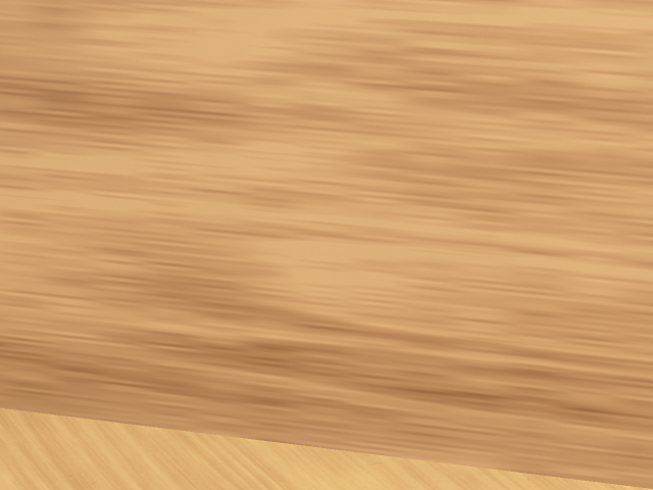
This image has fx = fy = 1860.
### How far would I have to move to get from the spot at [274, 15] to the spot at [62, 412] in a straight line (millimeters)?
Approx. 172 millimeters.

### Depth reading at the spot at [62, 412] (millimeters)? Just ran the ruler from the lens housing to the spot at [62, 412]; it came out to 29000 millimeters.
About 669 millimeters, going by the photo. Is 29000 millimeters a typo?

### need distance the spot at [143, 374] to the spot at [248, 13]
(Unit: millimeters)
Approx. 139 millimeters.

